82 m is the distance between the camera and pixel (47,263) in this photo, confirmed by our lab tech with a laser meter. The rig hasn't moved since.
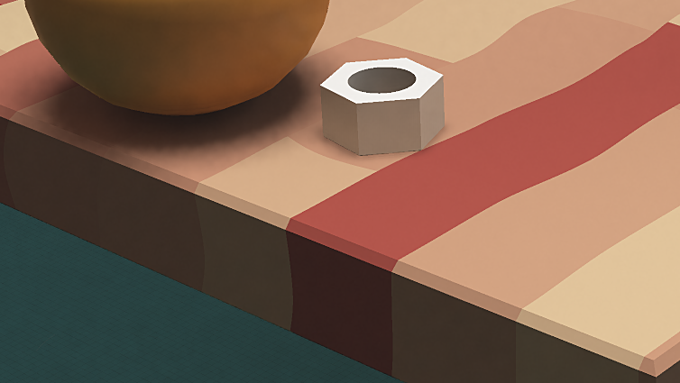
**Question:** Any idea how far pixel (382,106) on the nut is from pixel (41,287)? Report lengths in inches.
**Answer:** 64.7 inches

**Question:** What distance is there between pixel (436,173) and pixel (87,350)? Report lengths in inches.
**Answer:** 59.8 inches

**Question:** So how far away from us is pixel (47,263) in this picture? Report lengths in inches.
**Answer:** Roughly 82.1 inches. The 82 m figure must have the wrong number or unit.

